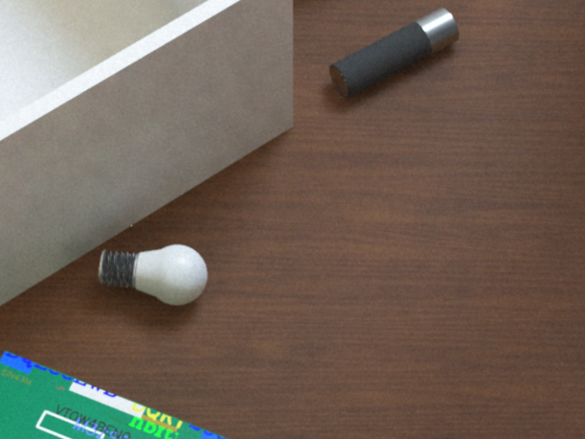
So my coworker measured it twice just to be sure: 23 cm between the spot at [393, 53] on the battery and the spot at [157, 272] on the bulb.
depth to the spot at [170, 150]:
139 cm
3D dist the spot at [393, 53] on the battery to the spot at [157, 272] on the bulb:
23 cm
